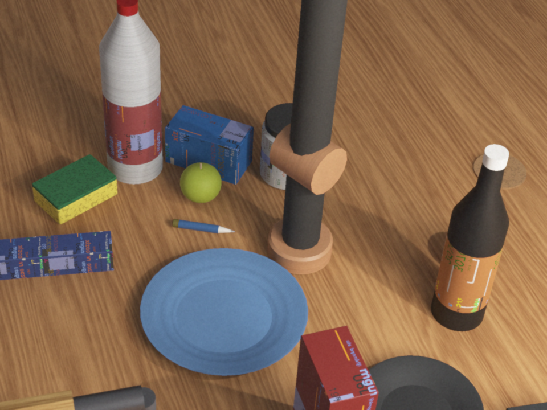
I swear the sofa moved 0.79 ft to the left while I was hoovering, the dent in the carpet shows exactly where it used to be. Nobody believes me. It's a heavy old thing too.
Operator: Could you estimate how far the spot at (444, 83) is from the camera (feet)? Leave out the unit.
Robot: 6.5
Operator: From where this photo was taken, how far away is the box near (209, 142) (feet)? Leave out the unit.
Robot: 5.6
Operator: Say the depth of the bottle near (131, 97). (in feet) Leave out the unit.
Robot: 5.3
